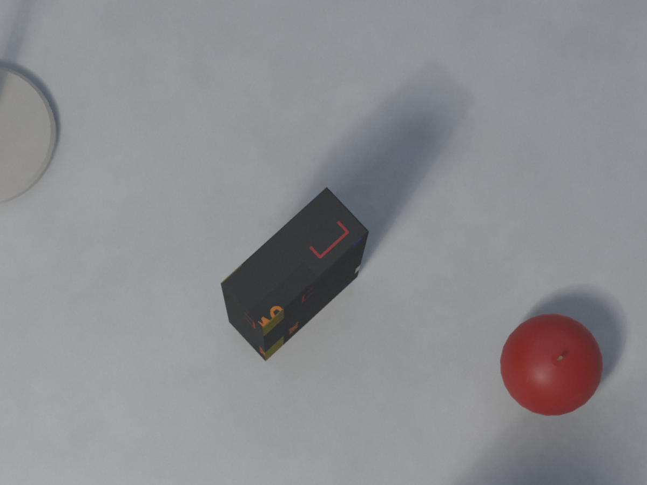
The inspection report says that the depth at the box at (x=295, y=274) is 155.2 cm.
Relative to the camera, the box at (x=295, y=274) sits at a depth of 155.2 cm.
